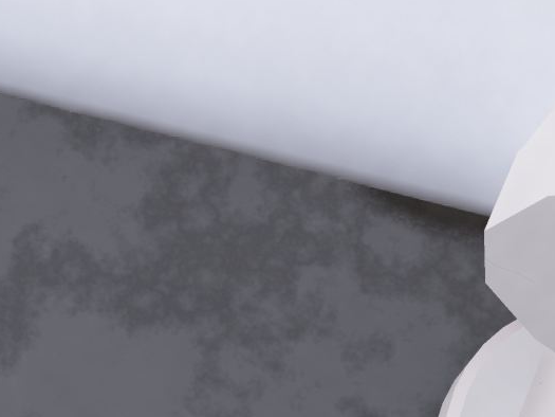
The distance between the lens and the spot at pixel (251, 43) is 18 centimeters.
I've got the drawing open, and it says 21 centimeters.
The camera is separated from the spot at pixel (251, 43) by 21 centimeters.
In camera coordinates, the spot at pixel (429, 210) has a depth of 57 centimeters.
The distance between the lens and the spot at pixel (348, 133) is 21 centimeters.
